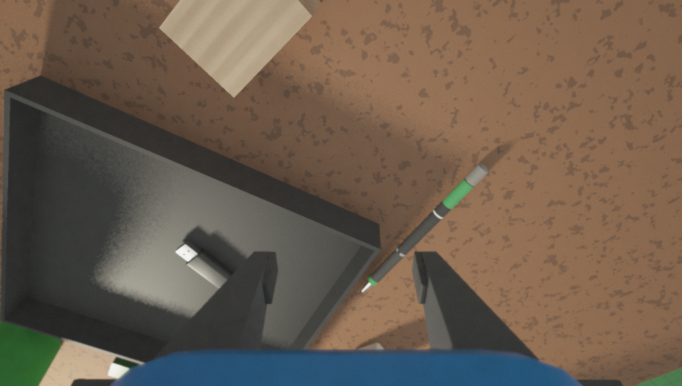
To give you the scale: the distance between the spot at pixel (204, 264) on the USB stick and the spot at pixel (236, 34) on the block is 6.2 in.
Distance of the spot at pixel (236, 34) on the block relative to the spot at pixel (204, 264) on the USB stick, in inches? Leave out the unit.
6.2
